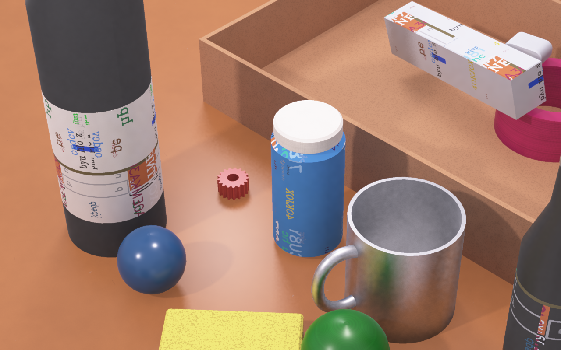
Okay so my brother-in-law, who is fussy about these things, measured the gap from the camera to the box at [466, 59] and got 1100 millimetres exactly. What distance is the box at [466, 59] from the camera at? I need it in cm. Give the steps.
Depth: about 110.0 cm (from the question)
Answer: 110.0 cm
